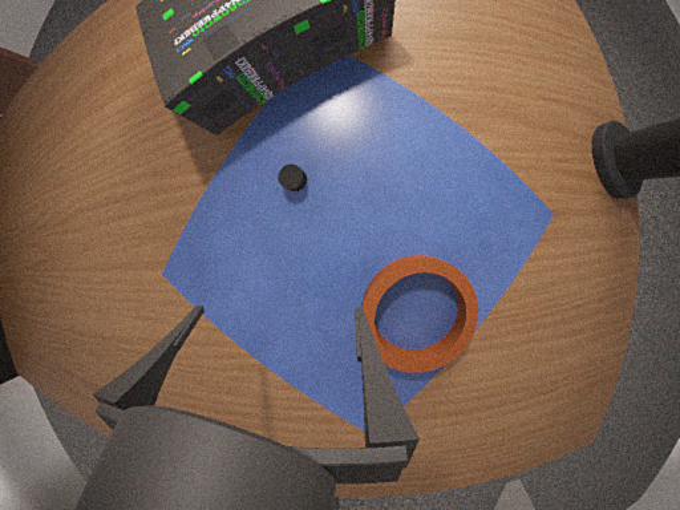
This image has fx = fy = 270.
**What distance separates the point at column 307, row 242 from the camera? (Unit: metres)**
0.234 m

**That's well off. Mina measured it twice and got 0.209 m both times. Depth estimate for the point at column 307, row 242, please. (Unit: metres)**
0.209 m

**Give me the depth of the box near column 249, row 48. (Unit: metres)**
0.132 m

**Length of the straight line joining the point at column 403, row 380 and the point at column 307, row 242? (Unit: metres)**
0.141 m

